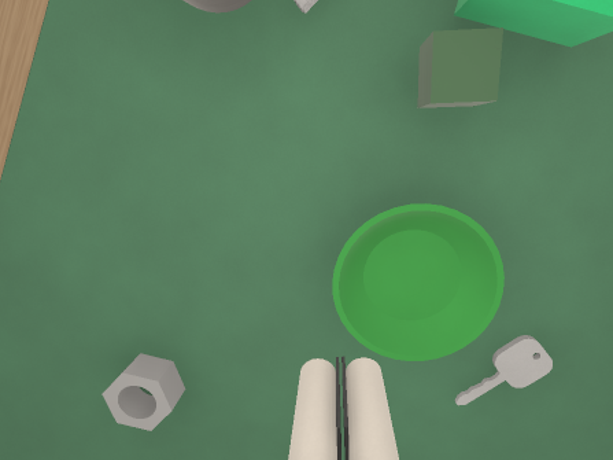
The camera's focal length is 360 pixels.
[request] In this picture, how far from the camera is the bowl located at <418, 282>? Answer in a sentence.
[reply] The camera sees the bowl located at <418, 282> at a depth of 17.3 centimeters.
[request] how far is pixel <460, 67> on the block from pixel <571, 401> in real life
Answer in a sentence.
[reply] The 3D distance between pixel <460, 67> on the block and pixel <571, 401> comes to 18.5 centimeters.
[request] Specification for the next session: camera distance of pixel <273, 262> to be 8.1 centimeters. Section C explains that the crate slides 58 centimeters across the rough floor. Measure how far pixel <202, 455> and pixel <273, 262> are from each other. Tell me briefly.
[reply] Between pixel <202, 455> and pixel <273, 262>, the distance is 13.2 centimeters.
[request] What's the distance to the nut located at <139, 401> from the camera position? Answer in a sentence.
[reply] Measured from the camera, the nut located at <139, 401> is 20.4 centimeters away.
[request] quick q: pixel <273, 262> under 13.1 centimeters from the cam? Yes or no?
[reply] no
